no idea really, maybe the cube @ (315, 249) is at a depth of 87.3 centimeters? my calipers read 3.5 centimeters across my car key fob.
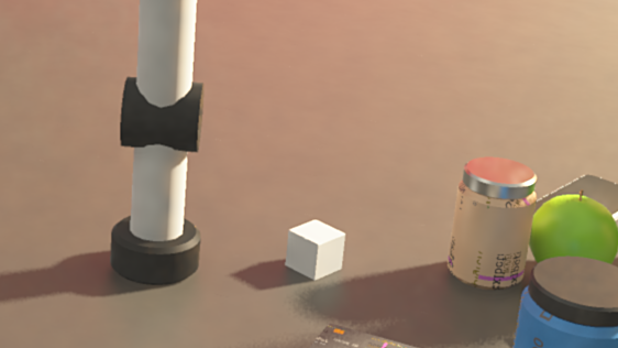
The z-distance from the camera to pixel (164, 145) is 103.7 centimeters.
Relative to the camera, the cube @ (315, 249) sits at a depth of 109.7 centimeters.
